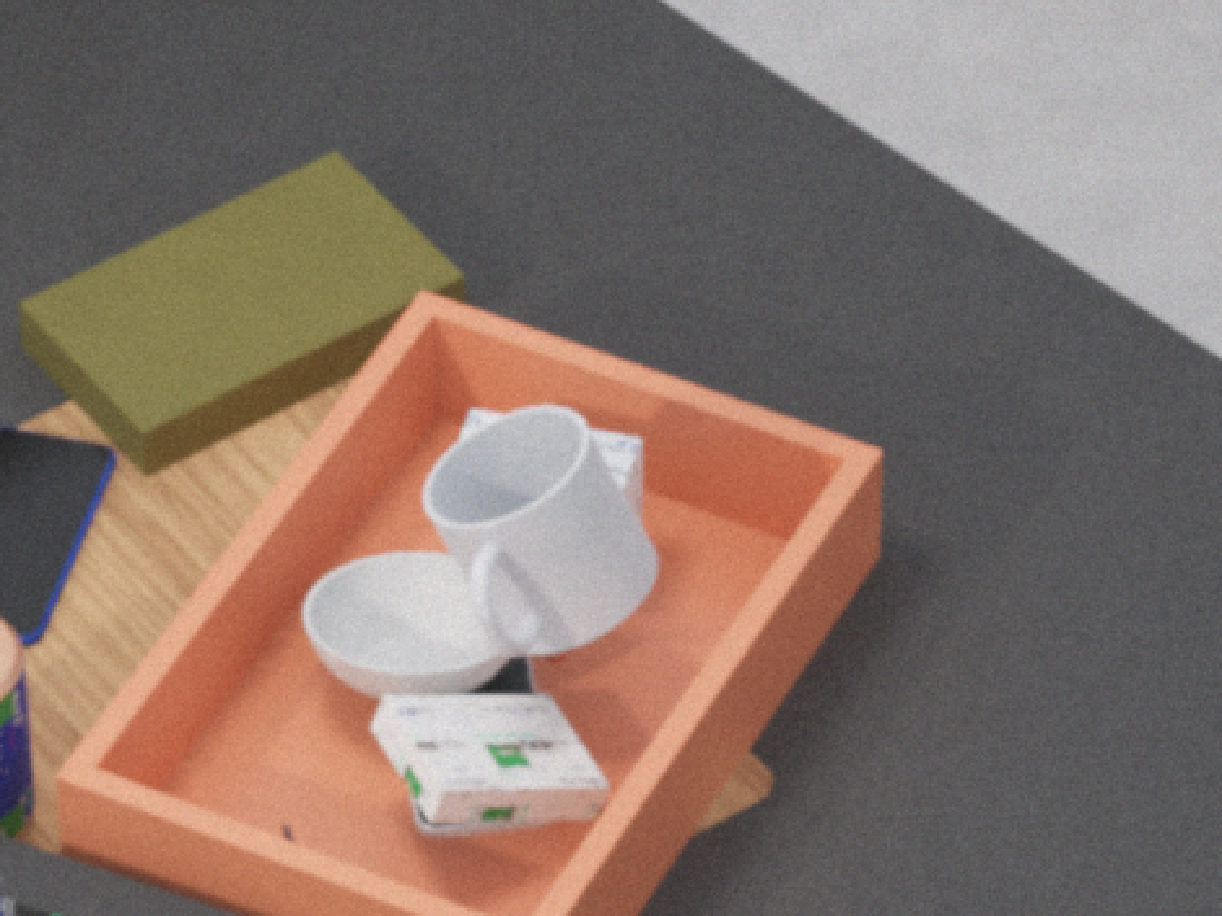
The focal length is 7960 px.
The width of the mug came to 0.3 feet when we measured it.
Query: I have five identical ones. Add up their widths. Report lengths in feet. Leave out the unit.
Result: 1.5
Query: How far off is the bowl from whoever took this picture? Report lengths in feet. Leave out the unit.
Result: 13.2
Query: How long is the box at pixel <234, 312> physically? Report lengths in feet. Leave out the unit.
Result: 0.7
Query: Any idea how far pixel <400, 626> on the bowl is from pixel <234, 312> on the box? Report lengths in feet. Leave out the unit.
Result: 0.8
